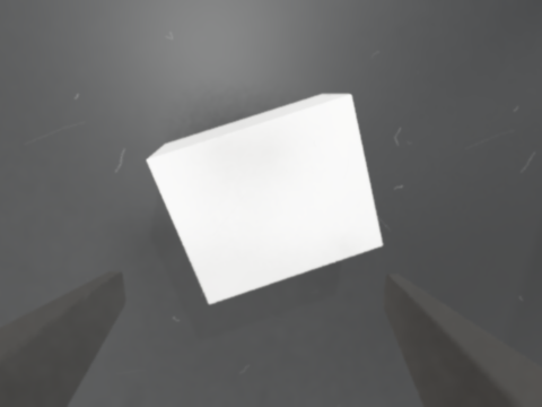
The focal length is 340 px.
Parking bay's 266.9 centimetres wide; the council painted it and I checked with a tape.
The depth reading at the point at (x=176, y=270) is 25 centimetres.
